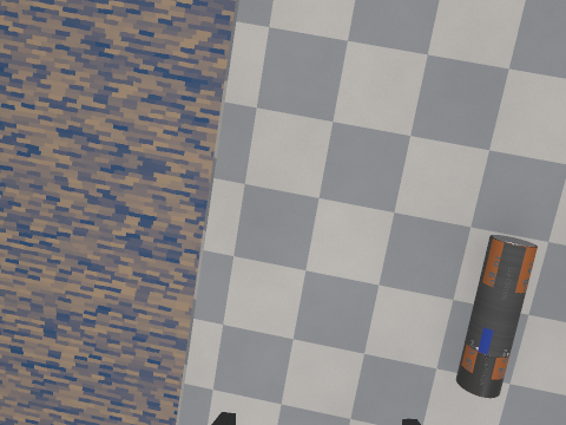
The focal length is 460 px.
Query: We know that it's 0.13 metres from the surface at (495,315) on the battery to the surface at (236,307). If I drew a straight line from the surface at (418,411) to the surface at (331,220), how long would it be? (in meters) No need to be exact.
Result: 0.11
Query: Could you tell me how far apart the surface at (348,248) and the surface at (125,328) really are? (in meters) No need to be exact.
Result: 1.26
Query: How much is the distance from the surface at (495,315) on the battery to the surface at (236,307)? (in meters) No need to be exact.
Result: 0.13
